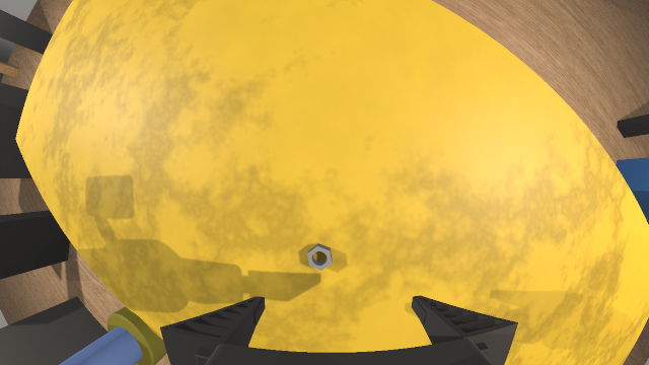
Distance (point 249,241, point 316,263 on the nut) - 6.4 cm
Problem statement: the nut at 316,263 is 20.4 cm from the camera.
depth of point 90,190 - 22.9 cm
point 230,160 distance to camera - 21.4 cm
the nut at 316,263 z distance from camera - 20.4 cm
